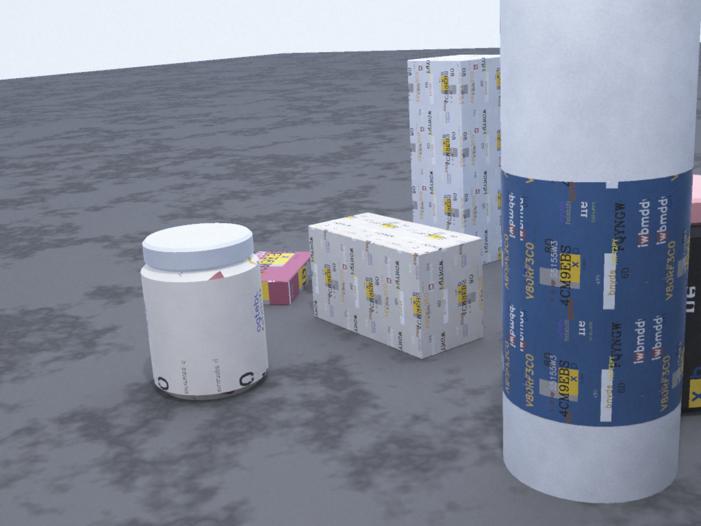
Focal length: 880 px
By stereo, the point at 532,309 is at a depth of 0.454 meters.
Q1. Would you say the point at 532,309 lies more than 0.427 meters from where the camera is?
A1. yes

